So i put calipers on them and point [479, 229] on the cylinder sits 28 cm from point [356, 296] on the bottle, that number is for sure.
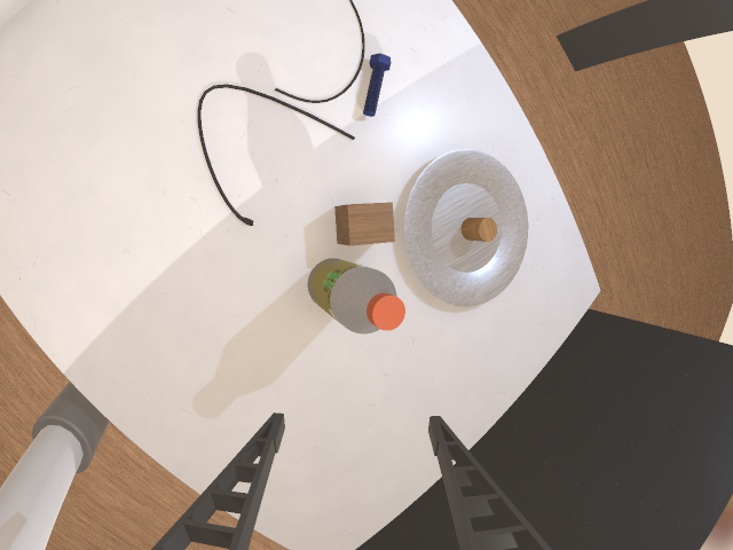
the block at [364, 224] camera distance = 50 cm
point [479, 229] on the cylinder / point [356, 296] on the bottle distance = 28 cm
